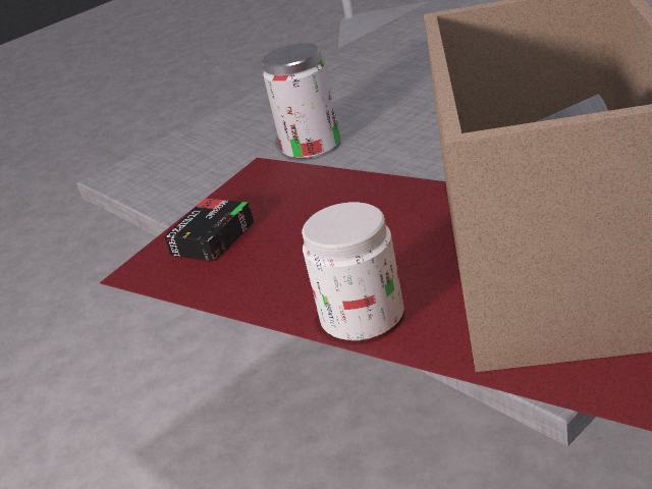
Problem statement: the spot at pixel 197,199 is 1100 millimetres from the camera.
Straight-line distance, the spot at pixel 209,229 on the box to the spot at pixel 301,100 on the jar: 233 millimetres.
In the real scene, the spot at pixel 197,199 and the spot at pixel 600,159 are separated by 614 millimetres, point to point.
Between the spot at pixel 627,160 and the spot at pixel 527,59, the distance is 290 millimetres.
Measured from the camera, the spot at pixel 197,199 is 1100 millimetres away.
